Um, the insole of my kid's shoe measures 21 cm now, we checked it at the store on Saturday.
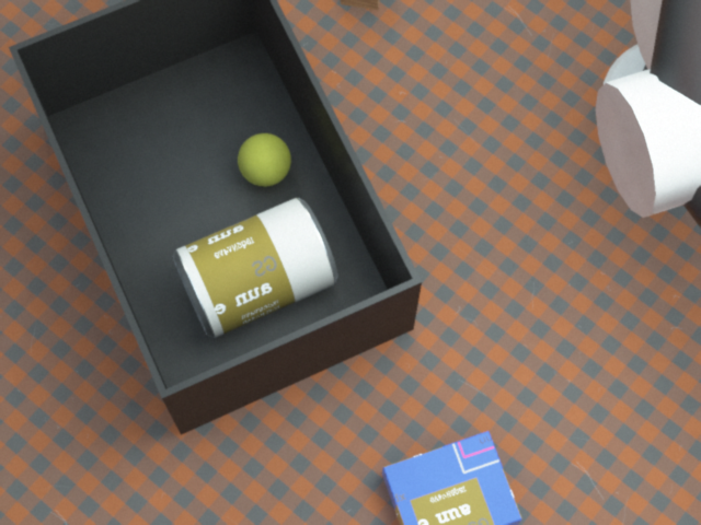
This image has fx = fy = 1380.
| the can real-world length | 11.1 cm. |
